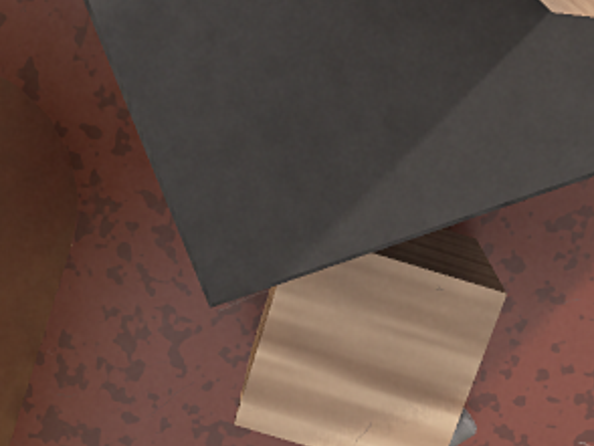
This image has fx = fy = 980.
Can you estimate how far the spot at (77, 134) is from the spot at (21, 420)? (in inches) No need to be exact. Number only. 3
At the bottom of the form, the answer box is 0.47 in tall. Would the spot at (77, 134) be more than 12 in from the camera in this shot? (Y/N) N
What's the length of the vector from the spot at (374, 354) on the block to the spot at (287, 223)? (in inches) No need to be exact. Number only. 2
